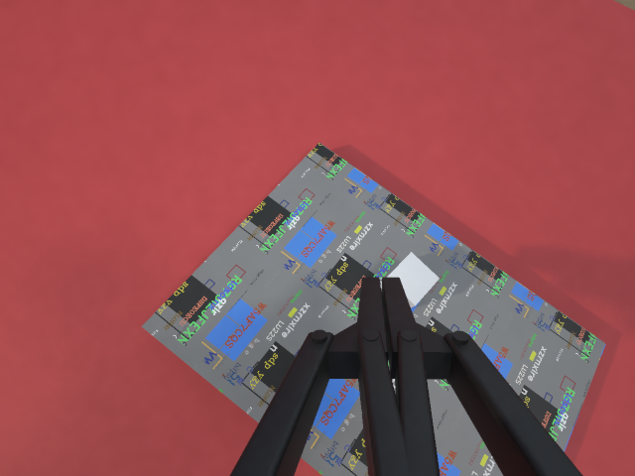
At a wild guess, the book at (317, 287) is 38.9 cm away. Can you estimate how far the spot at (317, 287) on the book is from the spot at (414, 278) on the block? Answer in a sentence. The Euclidean distance from the spot at (414, 278) on the block to the spot at (317, 287) on the book measures 5.1 cm.
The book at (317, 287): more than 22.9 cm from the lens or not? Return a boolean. False
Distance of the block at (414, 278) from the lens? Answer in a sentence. The block at (414, 278) has a depth from the camera of 16.7 cm.
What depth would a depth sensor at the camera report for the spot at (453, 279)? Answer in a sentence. The camera sees the spot at (453, 279) at a depth of 18.7 cm.
